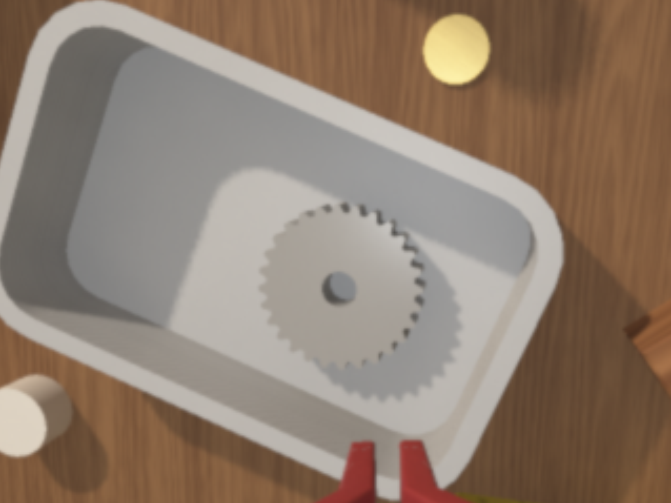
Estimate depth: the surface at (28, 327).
251 mm
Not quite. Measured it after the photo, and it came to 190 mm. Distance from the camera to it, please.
190 mm
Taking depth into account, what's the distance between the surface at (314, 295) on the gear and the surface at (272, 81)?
57 mm
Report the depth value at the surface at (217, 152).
206 mm
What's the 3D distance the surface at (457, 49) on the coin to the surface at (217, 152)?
70 mm
